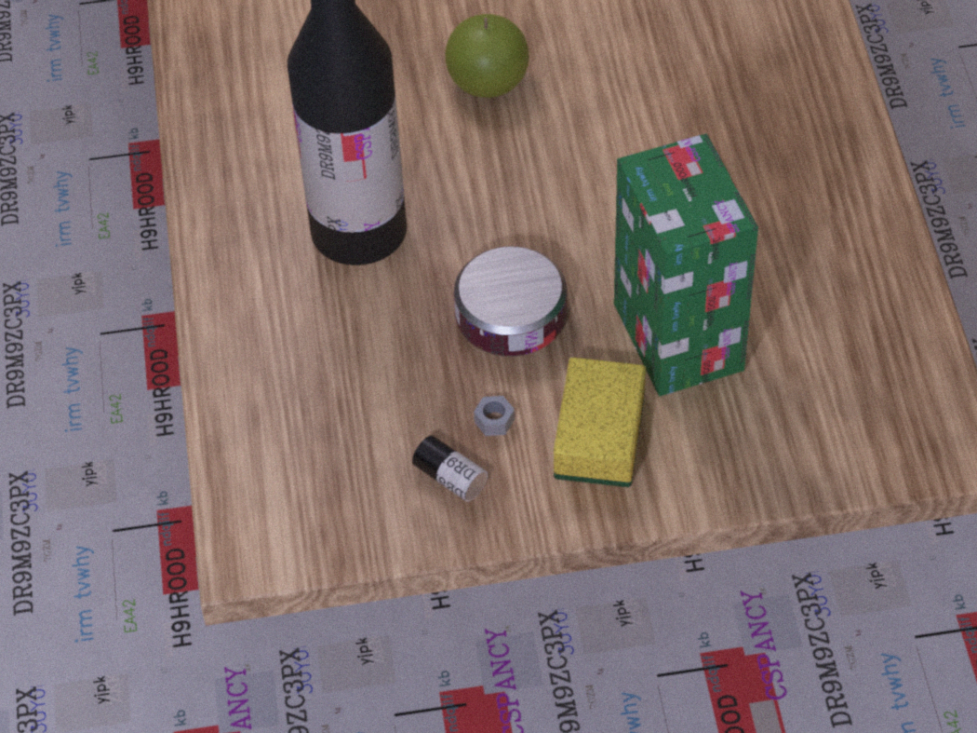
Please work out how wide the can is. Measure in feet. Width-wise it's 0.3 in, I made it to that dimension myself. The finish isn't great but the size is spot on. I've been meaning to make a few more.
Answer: Roughly 0.3 feet. The 0.3 in figure must have the wrong number or unit.
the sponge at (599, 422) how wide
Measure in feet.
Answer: It measures about 0.2 feet.
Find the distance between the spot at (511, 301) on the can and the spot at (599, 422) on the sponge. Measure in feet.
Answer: Looks like 0.4 feet.
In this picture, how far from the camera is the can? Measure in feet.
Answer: The depth is 5.7 feet.
